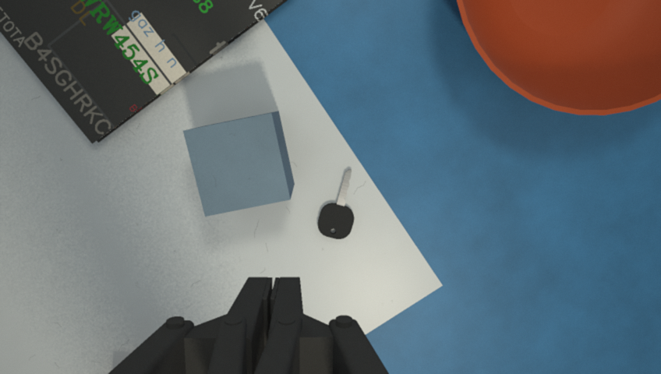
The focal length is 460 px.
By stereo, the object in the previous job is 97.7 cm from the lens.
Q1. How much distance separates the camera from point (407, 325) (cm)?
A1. around 34.9 cm

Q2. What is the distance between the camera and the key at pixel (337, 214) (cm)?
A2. around 32.7 cm

